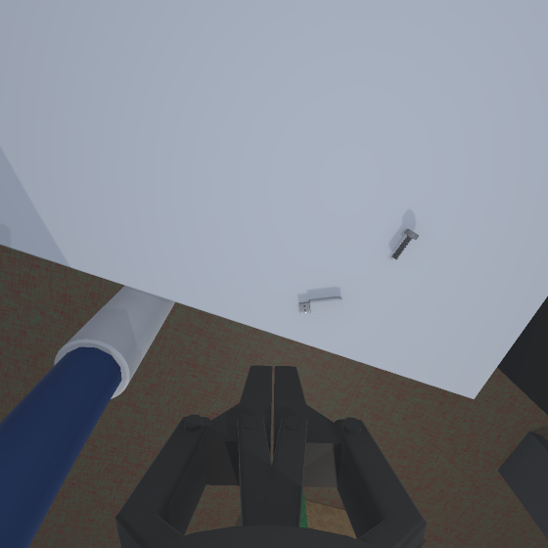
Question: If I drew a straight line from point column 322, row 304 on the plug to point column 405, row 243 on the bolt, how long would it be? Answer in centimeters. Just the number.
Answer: 11.6

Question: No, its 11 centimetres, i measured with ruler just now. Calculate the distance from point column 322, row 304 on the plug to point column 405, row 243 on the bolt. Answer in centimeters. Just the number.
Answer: 11

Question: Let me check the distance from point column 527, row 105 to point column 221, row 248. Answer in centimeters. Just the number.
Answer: 32.8

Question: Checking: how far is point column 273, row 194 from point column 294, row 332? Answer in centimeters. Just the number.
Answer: 16.2

